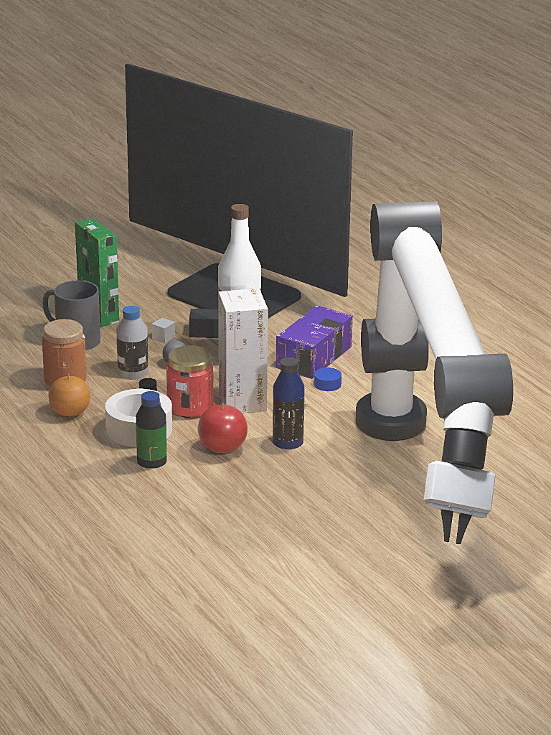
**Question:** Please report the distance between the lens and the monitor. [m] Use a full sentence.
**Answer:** The range from the camera to the monitor is 3.55 meters.

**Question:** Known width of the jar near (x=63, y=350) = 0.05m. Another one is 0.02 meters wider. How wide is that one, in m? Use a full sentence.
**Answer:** That comes to 0.07 meters.

